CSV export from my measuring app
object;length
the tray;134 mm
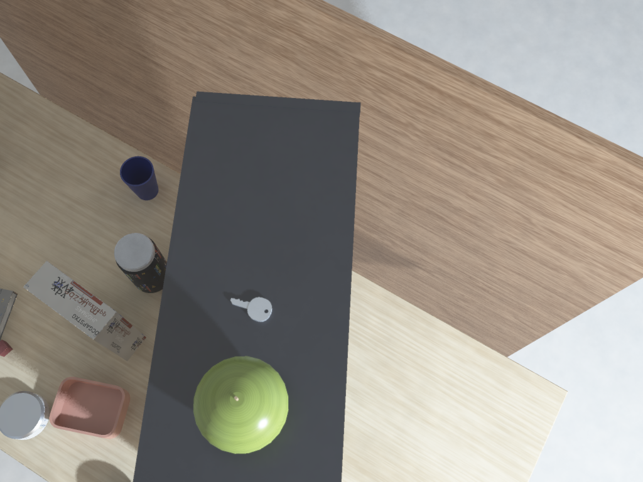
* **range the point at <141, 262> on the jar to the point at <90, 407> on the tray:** 303 mm.
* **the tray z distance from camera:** 1200 mm.
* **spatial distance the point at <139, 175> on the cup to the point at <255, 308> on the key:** 812 mm.
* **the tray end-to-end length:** 134 mm.
